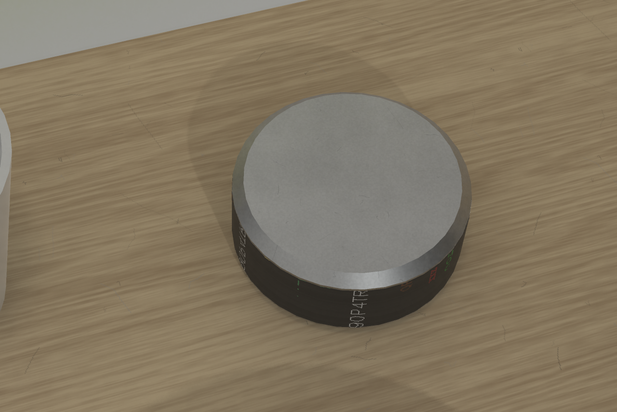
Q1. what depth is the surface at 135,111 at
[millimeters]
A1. It's about 537 millimetres away.

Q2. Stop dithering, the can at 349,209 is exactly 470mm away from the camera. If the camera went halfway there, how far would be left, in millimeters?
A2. That comes to 235 millimetres.

